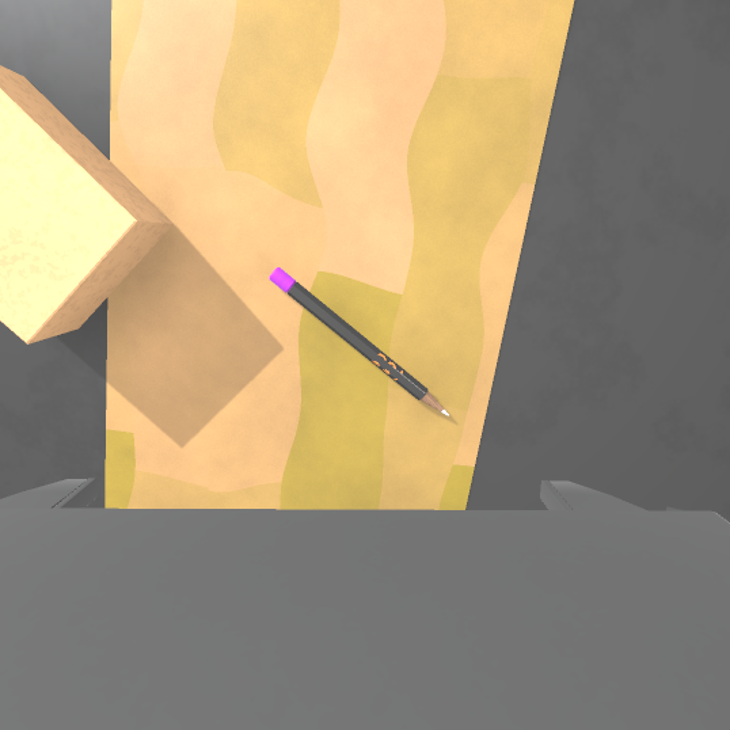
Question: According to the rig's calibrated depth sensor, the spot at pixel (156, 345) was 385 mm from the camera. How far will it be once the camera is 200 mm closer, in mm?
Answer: That comes to 185 mm.

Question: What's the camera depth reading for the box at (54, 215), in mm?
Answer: The z-distance from the camera to the box at (54, 215) is 303 mm.

